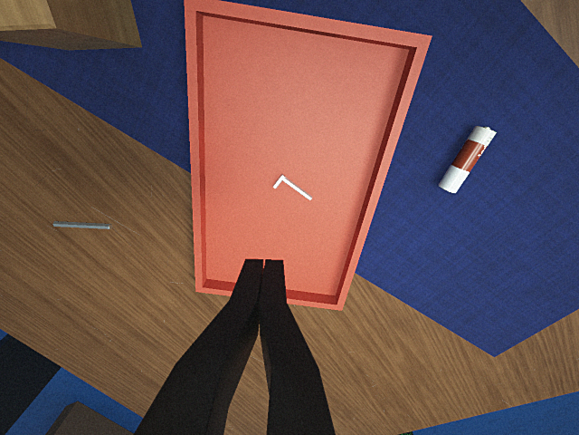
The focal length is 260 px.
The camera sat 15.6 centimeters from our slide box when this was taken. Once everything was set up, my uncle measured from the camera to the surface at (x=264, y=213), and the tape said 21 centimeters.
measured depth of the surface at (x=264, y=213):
21 centimeters
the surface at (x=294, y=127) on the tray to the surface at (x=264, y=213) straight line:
7.1 centimeters
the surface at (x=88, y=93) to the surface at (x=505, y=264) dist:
35.5 centimeters
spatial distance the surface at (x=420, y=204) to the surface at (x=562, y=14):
13.2 centimeters
